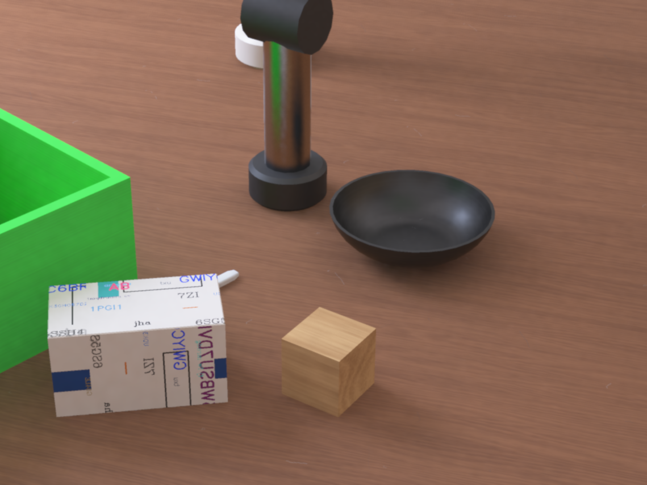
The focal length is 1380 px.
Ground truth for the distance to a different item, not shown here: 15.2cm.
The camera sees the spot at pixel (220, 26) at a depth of 168.6cm.
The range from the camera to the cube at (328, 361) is 101.9cm.
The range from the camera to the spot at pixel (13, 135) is 119.2cm.
